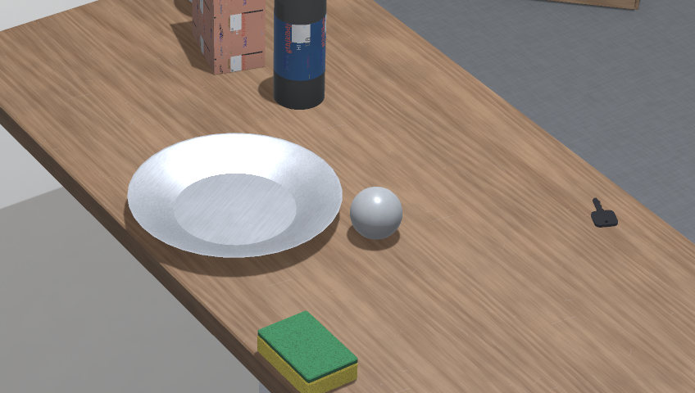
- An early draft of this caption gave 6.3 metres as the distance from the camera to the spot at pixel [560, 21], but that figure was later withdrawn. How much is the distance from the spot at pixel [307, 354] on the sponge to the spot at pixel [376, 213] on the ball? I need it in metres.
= 0.2
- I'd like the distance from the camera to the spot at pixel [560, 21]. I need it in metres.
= 4.8
